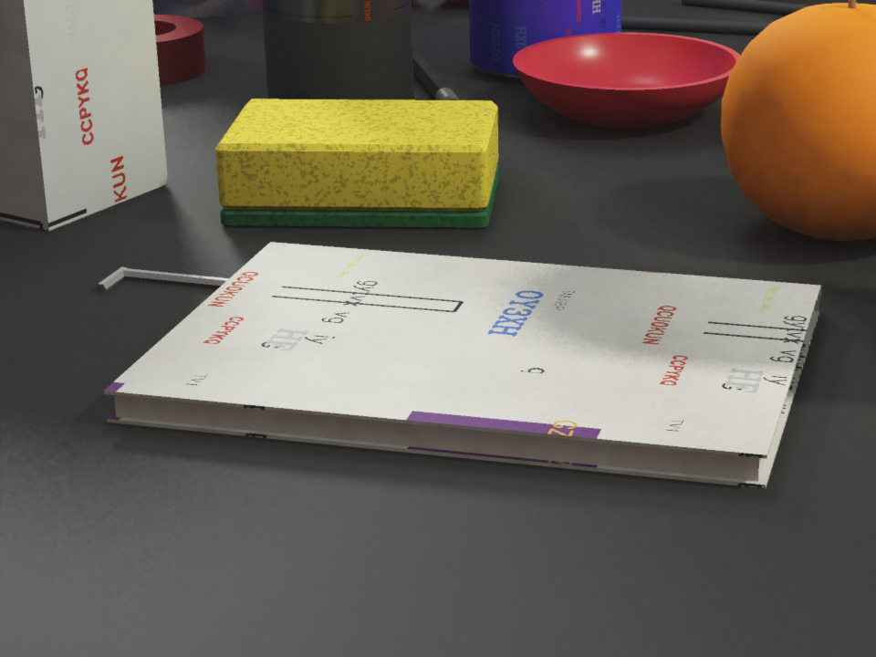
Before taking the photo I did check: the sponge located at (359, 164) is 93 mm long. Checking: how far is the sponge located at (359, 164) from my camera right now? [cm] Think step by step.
Real size: about 9.3 cm (from the question)
Endpoints: (216, 164), (496, 164)
Size in pixels = 496 - 216 = 280 px
Focal length: about 1930 px
Depth = focal length * real size / size in pixels = 1930 * 9.3 / 280 = 64.1 cm
